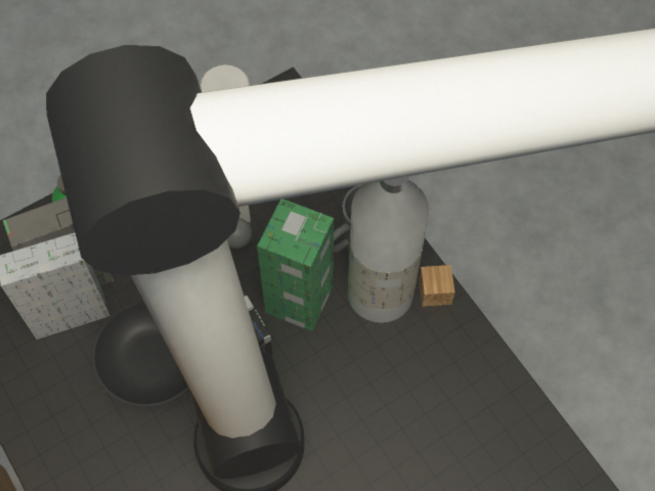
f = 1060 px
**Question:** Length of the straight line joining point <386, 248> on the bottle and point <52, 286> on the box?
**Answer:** Just about 40.6 cm.

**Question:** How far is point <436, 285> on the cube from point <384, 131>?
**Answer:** Looks like 69 cm.

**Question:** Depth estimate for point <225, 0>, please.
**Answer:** About 272.4 cm from the camera.

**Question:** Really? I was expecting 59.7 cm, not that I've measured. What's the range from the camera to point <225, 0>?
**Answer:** Approximately 272.4 cm.

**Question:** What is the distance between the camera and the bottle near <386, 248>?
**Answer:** Somewhere near 119.3 cm.

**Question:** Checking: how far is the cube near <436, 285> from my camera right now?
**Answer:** Somewhere near 137.2 cm.

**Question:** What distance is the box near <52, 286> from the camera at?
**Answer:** It's about 127.1 cm away.

